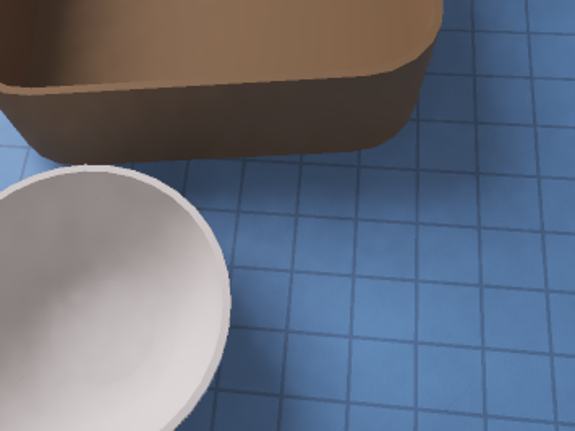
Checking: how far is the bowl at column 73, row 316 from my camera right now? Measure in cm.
26.2 centimeters
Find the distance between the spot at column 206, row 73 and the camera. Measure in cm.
31.4 centimeters
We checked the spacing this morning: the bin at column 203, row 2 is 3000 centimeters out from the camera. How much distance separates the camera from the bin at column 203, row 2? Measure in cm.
That 3000 centimeters doesn't fit this picture. I'd estimate 33.2 centimeters.
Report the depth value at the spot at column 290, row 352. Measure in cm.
25.9 centimeters
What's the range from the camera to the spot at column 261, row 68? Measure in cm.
31.4 centimeters
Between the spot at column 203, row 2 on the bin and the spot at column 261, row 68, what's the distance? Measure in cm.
5.5 centimeters
